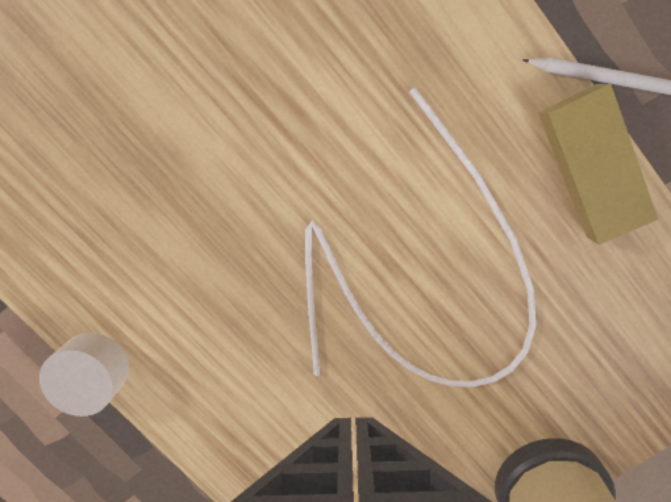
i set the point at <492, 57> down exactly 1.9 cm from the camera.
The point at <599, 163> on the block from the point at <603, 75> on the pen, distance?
5.6 cm

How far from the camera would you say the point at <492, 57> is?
It looks closer to 35.8 cm, so I'd double-check that 1.9 cm.

